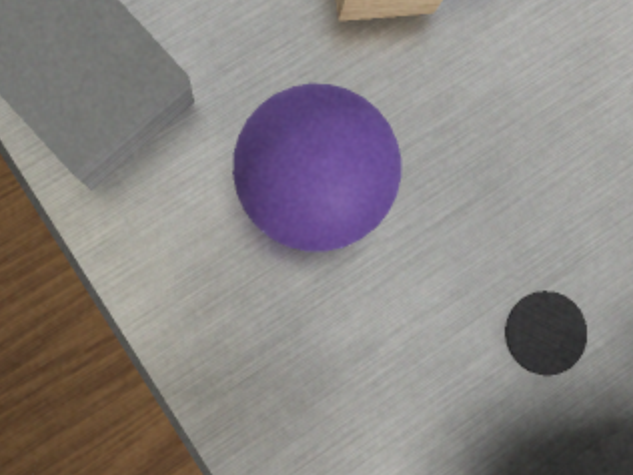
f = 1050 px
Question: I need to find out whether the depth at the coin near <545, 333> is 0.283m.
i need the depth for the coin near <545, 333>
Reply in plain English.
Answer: It's 0.268m away.

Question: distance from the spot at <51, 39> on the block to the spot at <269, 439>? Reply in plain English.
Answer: The distance is about 0.108m.

